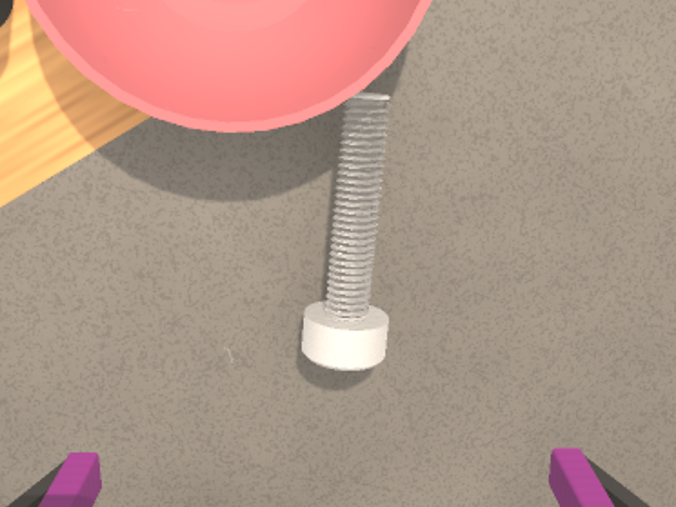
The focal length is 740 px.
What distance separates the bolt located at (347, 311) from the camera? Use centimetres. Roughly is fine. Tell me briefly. That's 26 centimeters.
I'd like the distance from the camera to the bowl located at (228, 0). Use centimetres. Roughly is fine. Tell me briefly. It's about 24 centimeters away.
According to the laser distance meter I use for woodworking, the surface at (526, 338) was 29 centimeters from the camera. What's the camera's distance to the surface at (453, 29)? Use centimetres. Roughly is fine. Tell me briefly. It's 25 centimeters away.
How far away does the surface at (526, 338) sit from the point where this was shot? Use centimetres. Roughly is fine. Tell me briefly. That's 29 centimeters.
